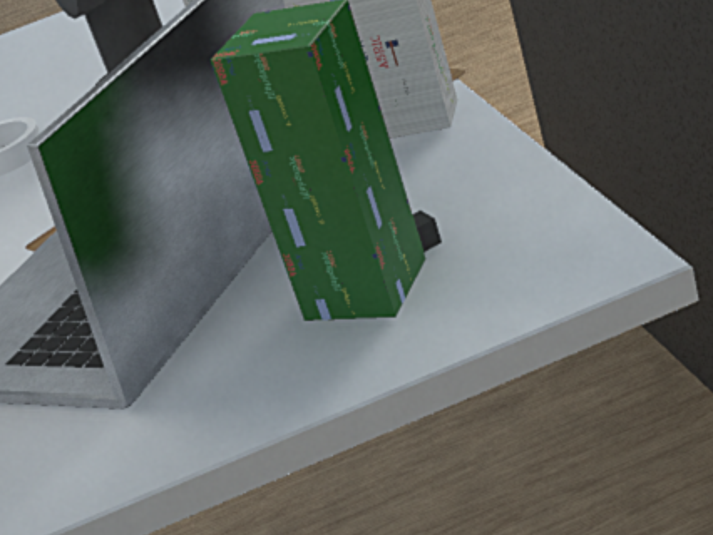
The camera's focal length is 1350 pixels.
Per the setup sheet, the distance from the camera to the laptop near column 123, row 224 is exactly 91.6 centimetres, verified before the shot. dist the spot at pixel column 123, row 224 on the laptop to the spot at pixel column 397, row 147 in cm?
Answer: 33.9 centimetres
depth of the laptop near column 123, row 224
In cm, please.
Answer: 91.6 centimetres
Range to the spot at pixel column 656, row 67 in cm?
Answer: 164.5 centimetres
